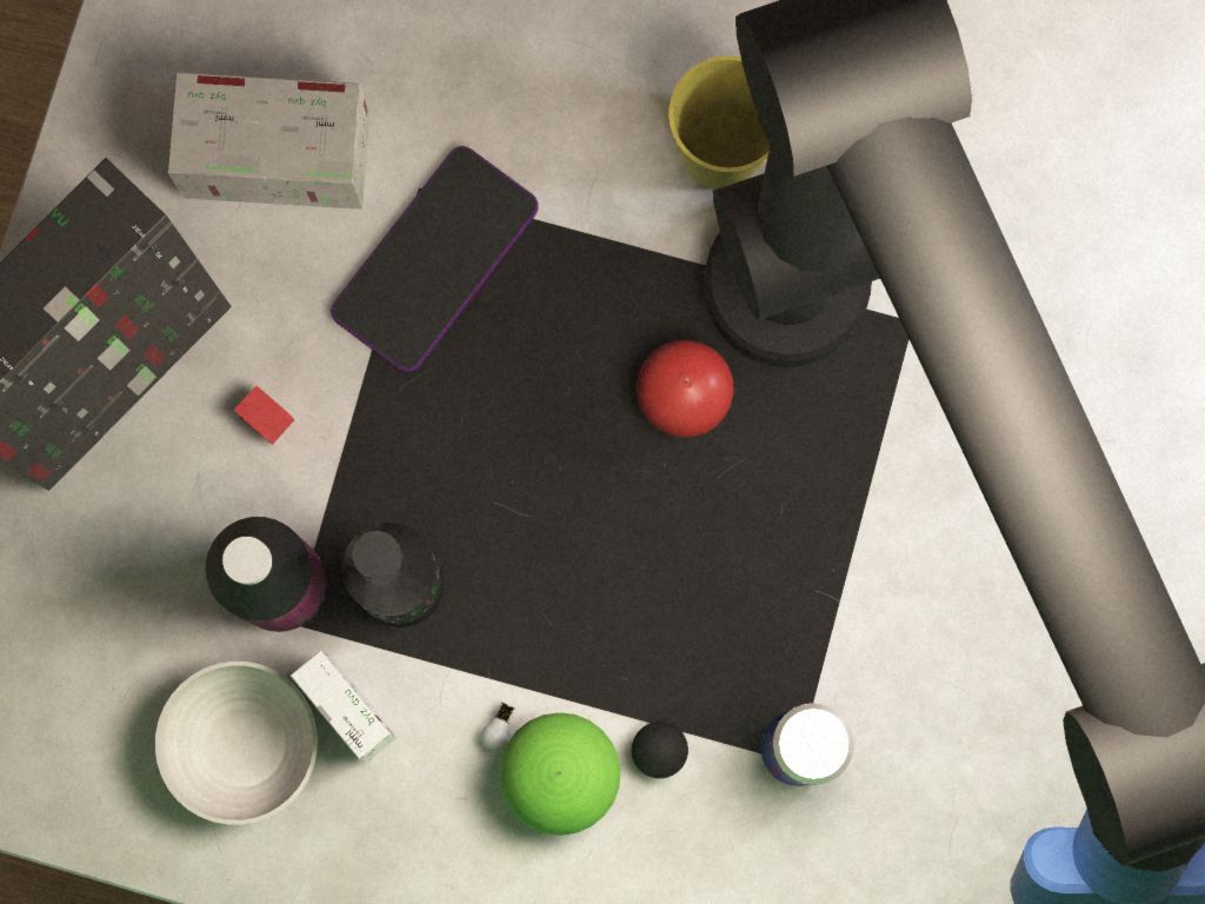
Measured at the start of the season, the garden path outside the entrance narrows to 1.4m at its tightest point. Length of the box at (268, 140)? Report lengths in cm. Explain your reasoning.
Distance ≈ 186.9 cm
Edges: (171, 134), (366, 146)
Size in the image = √((366 - 171)² + (146 - 134)²) = 195 px
Focal length ≈ 2680 px
Actual size = distance × size in the image / focal length = 186.9 × 195 / 2680 = 13.6 cm
